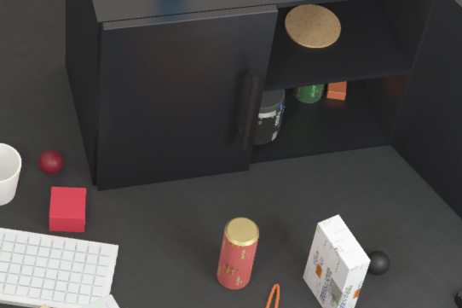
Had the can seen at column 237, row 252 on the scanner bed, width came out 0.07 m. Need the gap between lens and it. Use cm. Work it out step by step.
Actual size = 7.0 cm (as stated)
Endpoints: (220, 250), (254, 256)
Apparent size = sqrt((254 - 220)**2 + (256 - 250)**2) = 35 px
Focal length ~ 1340 px
Depth = focal length * actual size / apparent size = 1340 * 7.0 / 35 = 268.0 cm
